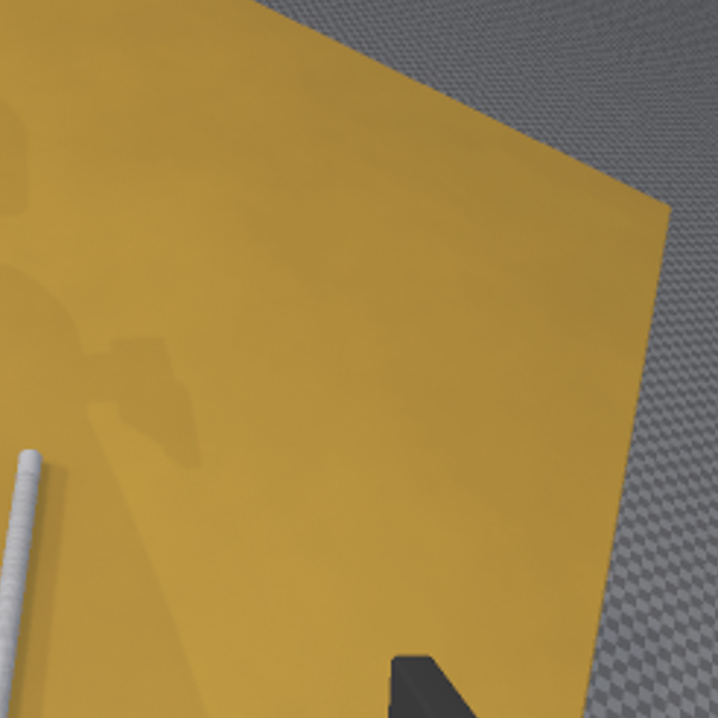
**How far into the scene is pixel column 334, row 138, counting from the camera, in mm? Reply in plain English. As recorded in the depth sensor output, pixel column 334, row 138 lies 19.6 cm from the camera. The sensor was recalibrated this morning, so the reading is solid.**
Relative to the camera, pixel column 334, row 138 sits at a depth of 196 mm.

